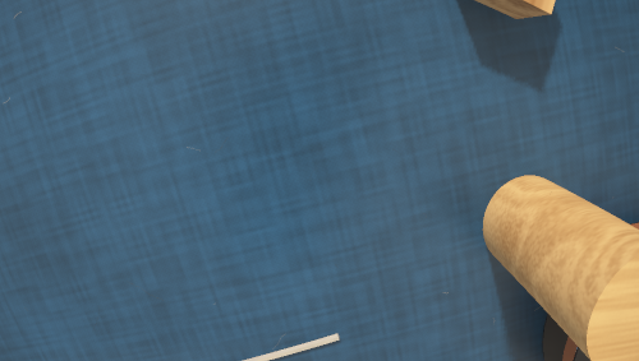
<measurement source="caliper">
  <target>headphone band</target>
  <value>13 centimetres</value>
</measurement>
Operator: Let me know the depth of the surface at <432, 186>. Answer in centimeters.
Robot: approximately 16.8 cm
